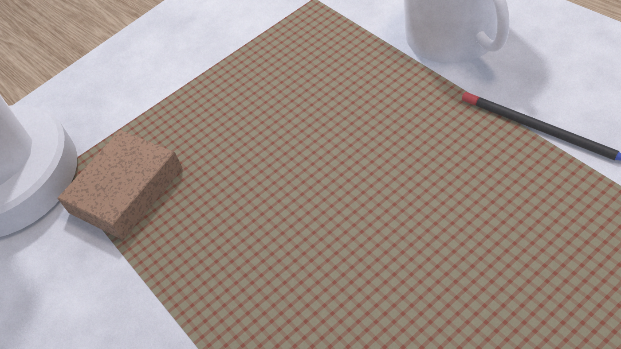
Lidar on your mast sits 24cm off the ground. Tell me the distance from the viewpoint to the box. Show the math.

Actual span: about 8.8 cm
Edges: (87, 222), (153, 143)
Apparent span = sqrt((153 - 87)^2 + (222 - 143)^2) = 103 px
Focal length: about 670 px
Depth = focal length * actual span / apparent span = 670 * 8.8 / 103 = 57.2 cm
